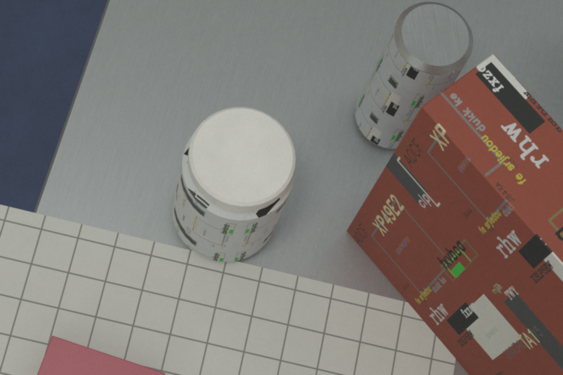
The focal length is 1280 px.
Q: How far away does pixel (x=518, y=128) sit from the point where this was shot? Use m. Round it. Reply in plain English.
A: Roughly 0.72 m from the viewpoint.
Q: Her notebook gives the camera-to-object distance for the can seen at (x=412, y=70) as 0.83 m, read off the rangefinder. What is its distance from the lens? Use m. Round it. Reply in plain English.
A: The answer is 0.83 m.
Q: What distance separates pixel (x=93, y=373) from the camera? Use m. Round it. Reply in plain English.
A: 0.83 m from the camera.
